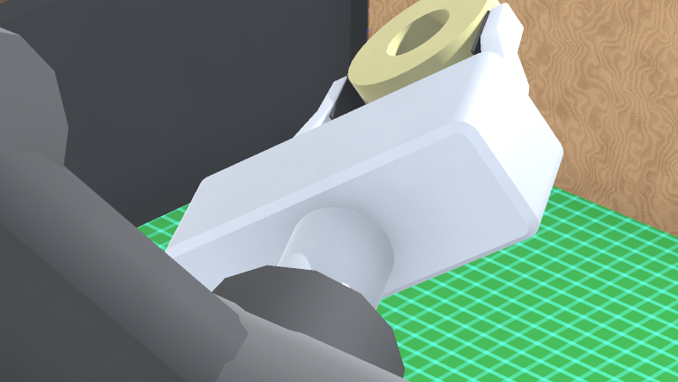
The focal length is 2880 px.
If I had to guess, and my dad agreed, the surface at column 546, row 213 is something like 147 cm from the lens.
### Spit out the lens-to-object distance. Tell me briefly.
Roughly 177 cm from the viewpoint.

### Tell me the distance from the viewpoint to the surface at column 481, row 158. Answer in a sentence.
It's about 108 cm away.

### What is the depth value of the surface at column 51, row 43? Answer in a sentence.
That's 169 cm.

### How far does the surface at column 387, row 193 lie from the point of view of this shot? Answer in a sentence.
I'd estimate 109 cm.

